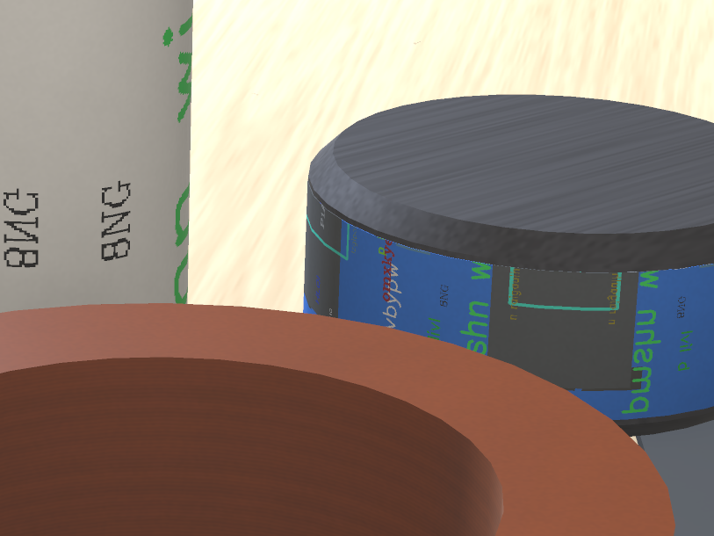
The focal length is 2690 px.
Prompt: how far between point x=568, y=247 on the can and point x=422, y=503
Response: Somewhere around 10.1 centimetres.

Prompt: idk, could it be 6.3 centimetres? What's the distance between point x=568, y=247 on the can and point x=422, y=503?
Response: About 10.1 centimetres, straight-line.

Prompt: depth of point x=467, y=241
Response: Approximately 42.3 centimetres.

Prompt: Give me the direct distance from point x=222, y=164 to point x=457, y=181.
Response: Roughly 13.3 centimetres in a straight line.

